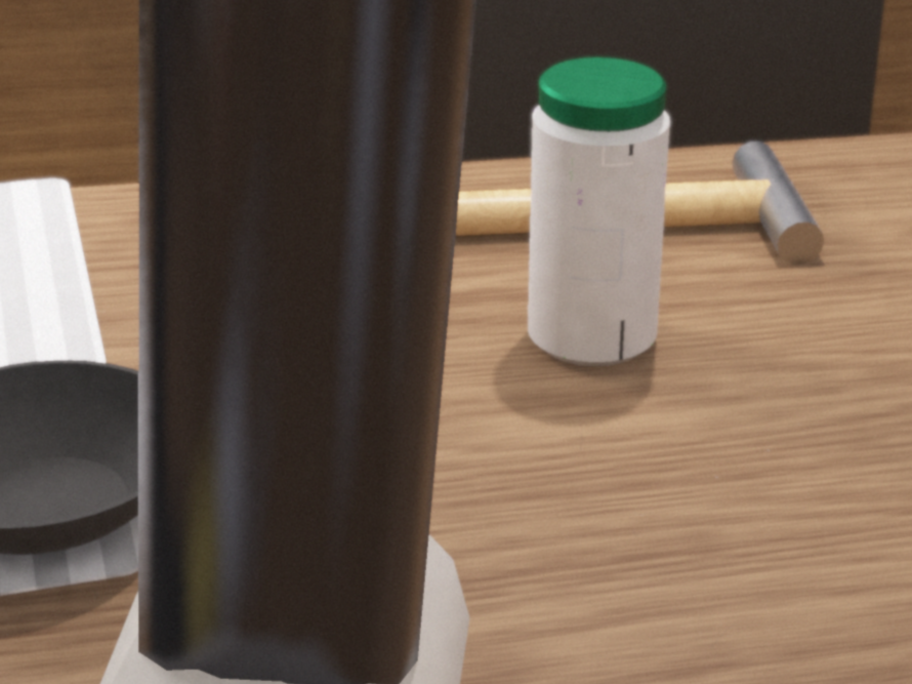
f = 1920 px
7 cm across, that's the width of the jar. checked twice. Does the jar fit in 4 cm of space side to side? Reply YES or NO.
NO

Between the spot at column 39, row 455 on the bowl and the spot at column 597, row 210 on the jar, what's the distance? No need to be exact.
Straight line: 30 cm.

